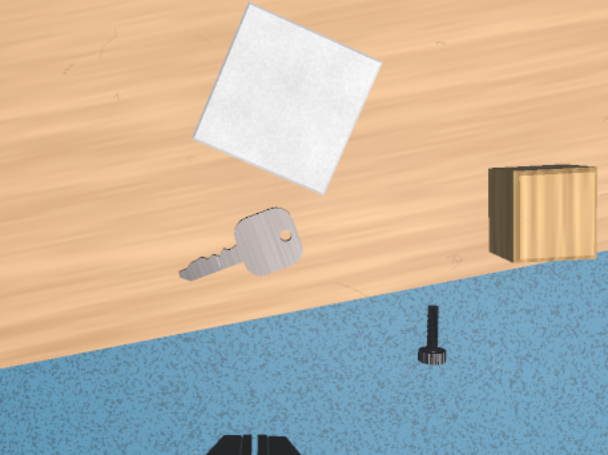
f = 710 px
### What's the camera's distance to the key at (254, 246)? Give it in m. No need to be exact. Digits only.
0.24

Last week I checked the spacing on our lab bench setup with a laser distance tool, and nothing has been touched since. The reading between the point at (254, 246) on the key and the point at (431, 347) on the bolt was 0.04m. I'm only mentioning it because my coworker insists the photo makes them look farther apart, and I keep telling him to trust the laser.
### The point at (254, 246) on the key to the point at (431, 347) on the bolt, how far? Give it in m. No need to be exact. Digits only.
0.04

